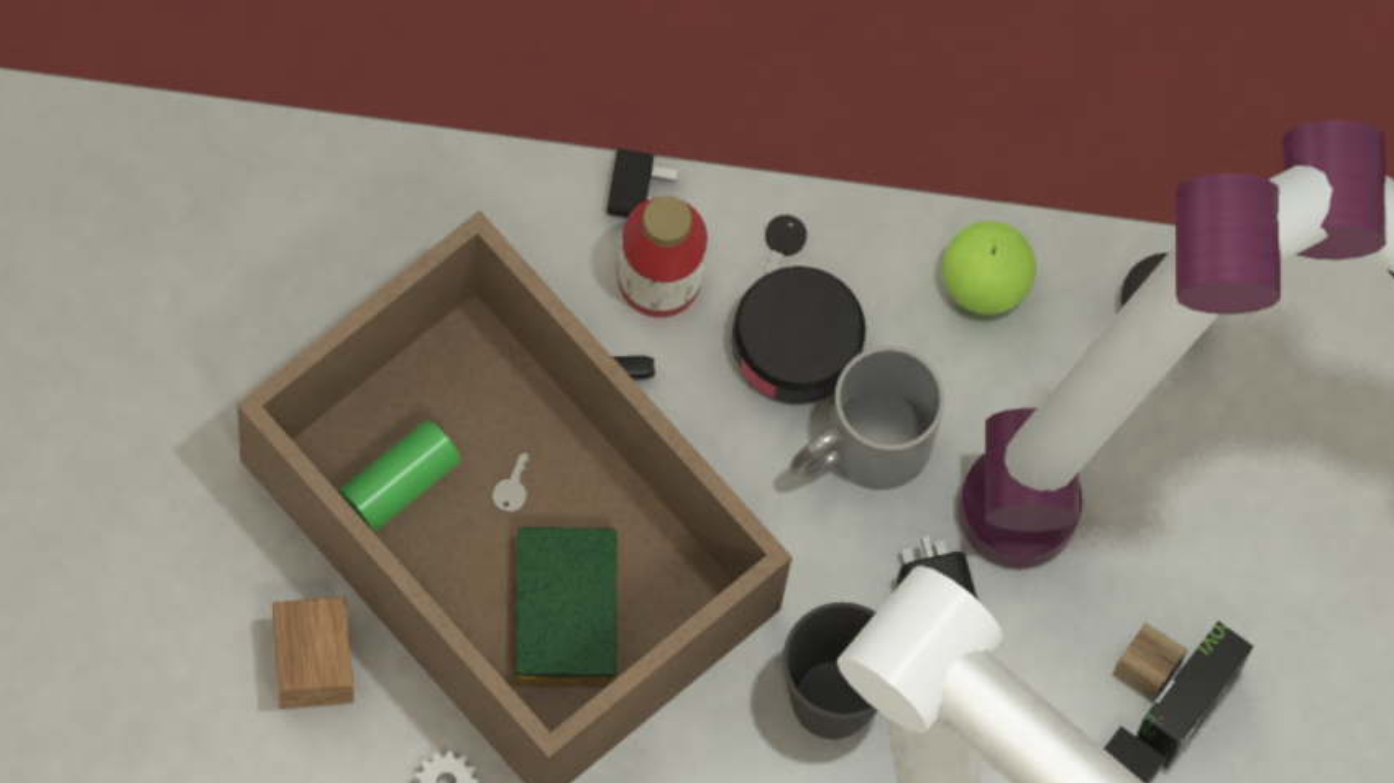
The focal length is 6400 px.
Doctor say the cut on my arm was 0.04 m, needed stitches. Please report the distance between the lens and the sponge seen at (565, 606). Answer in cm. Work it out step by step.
Actual span ≈ 6.4 cm
Opposite edges: (516, 606), (616, 606)
Span in pixels = 616 - 516 = 100 px
Depth = focal length * actual span / span in pixels = 6400 * 6.4 / 100 = 409.6 cm
